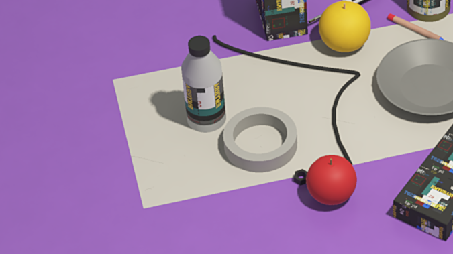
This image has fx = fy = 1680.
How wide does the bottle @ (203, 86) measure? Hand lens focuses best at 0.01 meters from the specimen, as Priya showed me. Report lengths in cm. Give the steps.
Depth ≈ 232.6 cm
Edges: (183, 85), (223, 82)
Apparent span = √((223 − 183)² + (85 − 82)²) = 40 px
True span = depth × apparent span / focal length = 232.6 × 40 / 1680 = 5.5 cm
